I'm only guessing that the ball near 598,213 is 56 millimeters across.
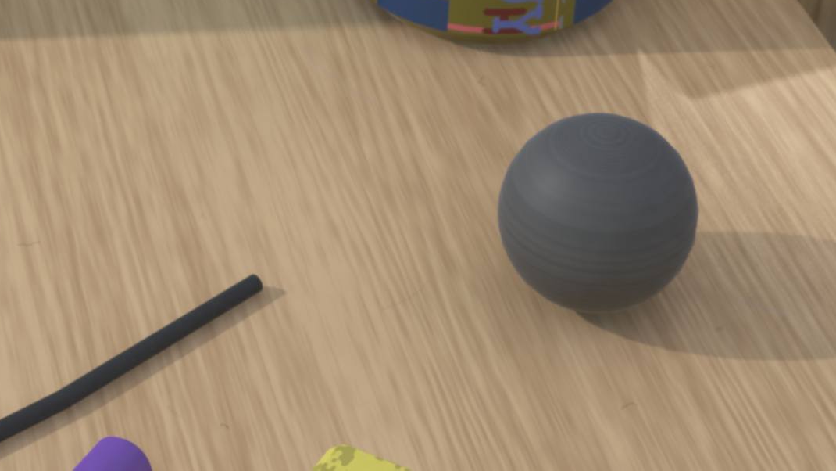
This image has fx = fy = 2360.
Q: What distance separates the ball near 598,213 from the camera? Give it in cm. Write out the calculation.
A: Real span: about 3.9 cm
Opposite edges: (526, 142), (668, 283)
Span in the image = sqrt((668 - 526)^2 + (283 - 142)^2) = 200 px
Depth = focal length * real span / span in the image = 2360 * 3.9 / 200 = 46.0 cm
